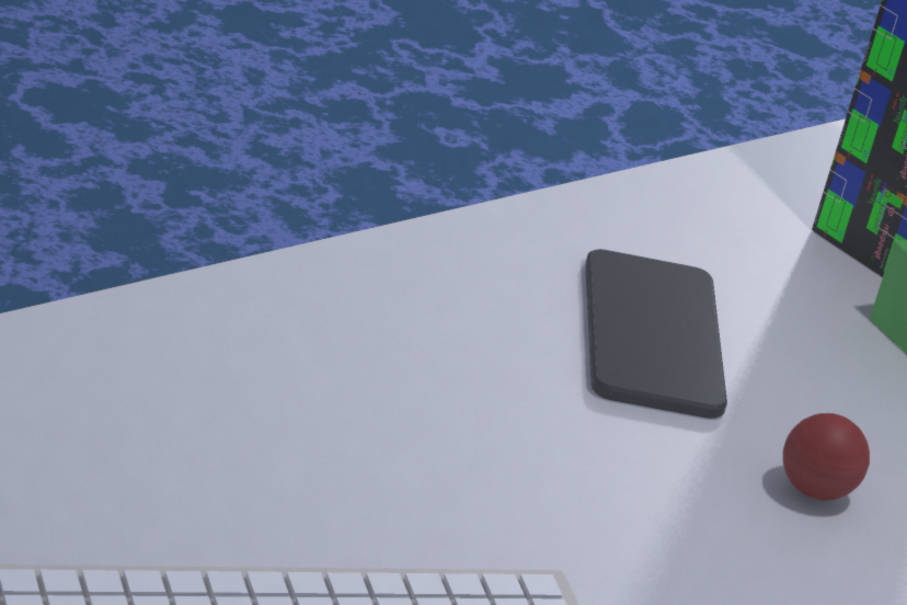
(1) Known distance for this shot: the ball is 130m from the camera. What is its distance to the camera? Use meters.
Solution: That 130m doesn't fit this picture. I'd estimate 1.66m.
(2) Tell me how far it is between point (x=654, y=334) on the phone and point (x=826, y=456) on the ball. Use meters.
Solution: 0.16m.
